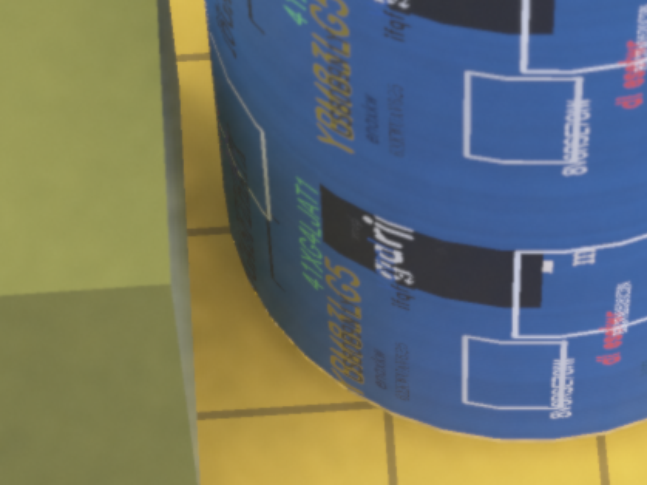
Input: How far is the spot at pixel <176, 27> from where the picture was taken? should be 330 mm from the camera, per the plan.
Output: The depth is 445 mm.
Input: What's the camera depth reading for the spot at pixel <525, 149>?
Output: That's 359 mm.
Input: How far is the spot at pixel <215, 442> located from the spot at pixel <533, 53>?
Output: ~90 mm
